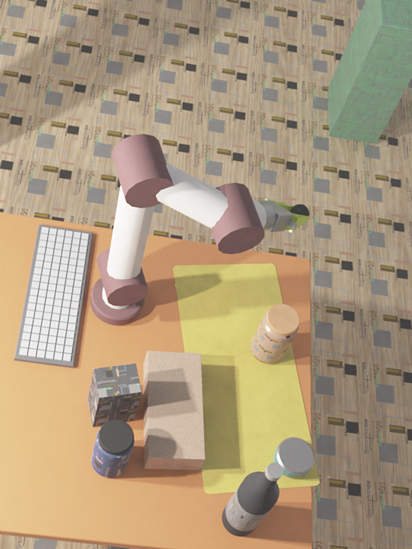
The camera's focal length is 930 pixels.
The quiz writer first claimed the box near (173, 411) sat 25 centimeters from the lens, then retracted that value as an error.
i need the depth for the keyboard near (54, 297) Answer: 211 centimeters
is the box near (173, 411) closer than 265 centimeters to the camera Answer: Yes
